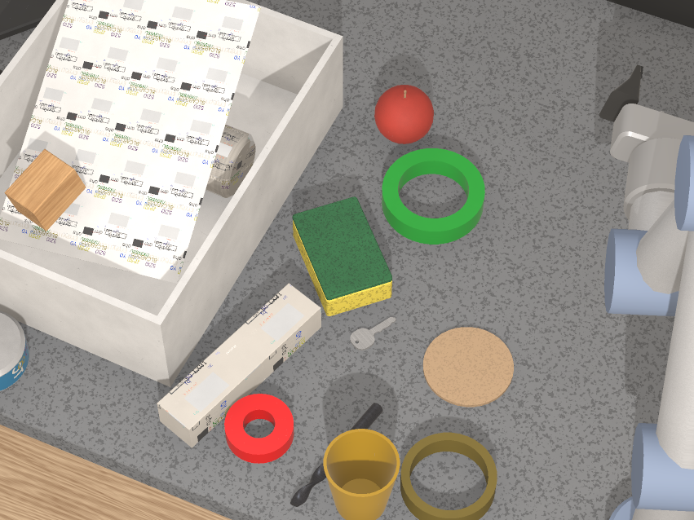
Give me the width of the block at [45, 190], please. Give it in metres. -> 0.07
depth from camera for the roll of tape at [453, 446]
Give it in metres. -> 1.76
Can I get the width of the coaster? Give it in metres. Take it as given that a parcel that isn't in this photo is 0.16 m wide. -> 0.09
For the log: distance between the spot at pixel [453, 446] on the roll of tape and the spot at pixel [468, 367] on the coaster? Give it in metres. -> 0.1
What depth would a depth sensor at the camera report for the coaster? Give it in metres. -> 1.82
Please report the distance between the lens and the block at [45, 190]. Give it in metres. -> 1.79
